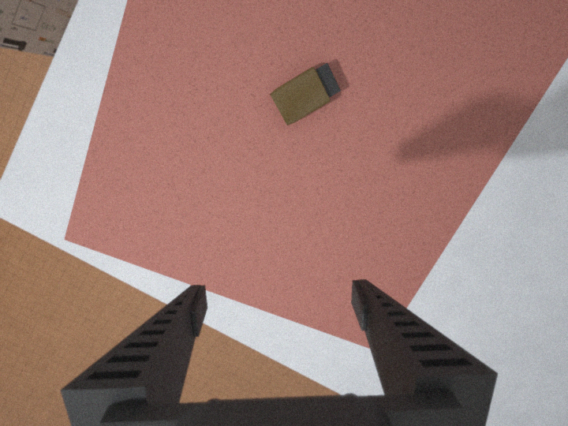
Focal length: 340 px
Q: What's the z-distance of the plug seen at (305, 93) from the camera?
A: 25.5 centimeters
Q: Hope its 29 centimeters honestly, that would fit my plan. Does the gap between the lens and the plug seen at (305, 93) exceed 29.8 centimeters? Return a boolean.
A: False
